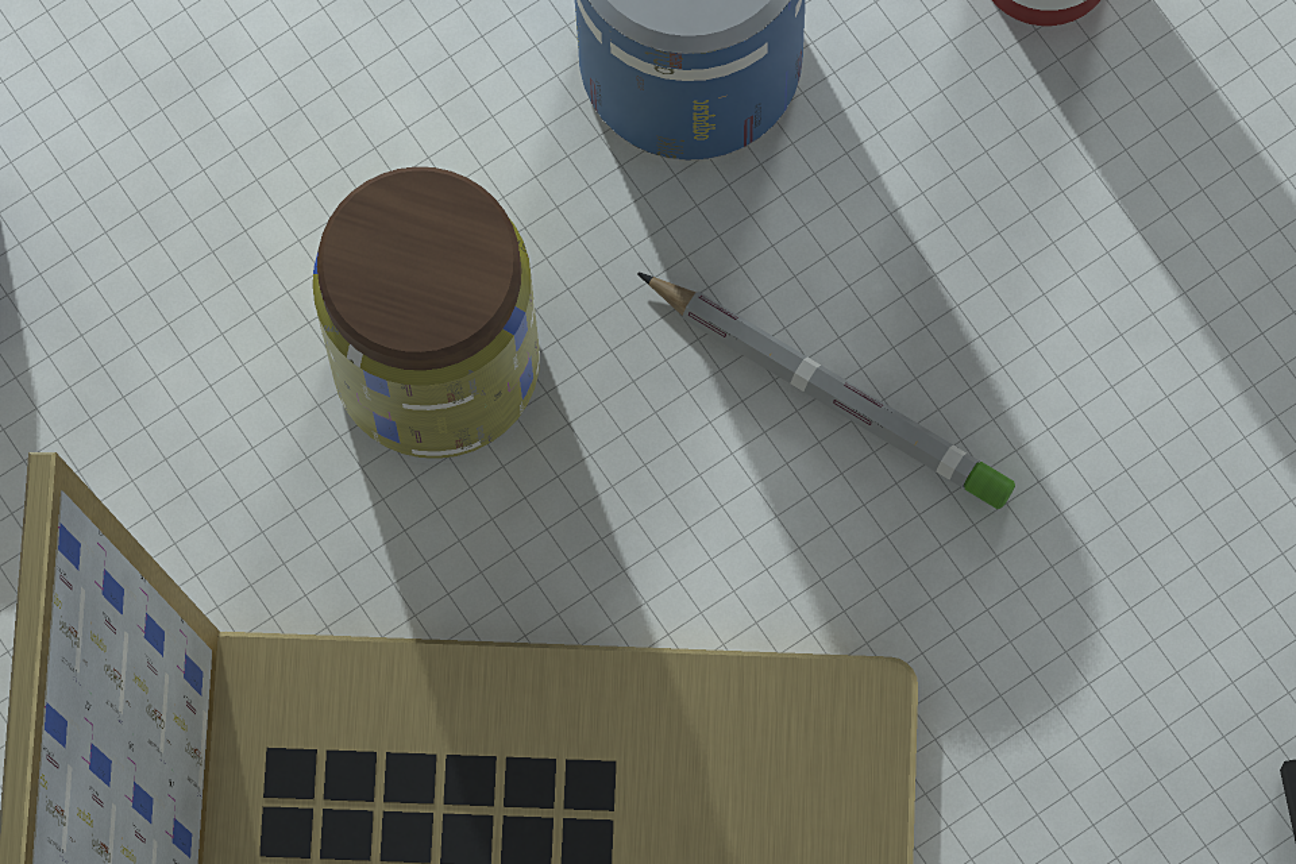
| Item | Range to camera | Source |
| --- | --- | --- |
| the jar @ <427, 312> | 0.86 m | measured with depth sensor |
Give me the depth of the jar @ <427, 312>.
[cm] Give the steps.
Depth ~ 86.0 cm (from the question)
So the depth is 86.0 cm.
